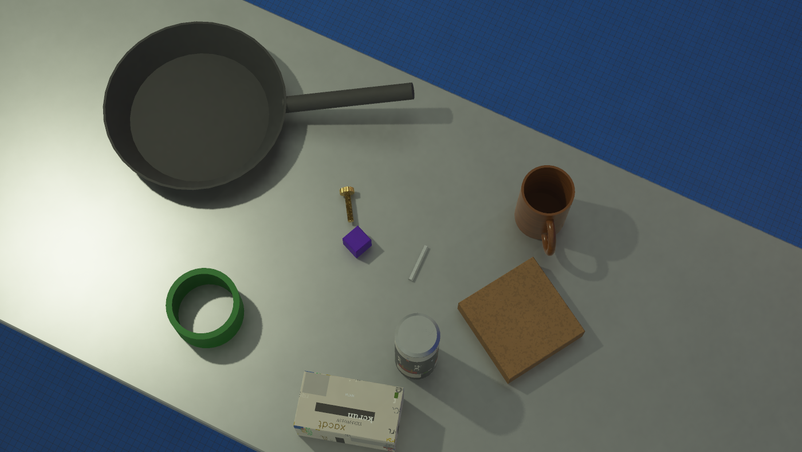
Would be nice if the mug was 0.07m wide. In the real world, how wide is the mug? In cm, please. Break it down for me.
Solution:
Depth ≈ 153.6 cm
Edges: (518, 198), (566, 216)
Span in pixels = √((566 - 518)² + (216 - 198)²) = 51 px
Focal length ≈ 1250 px
Real span = depth · span in pixels / focal length = 153.6 · 51 / 1250 = 6.3 cm
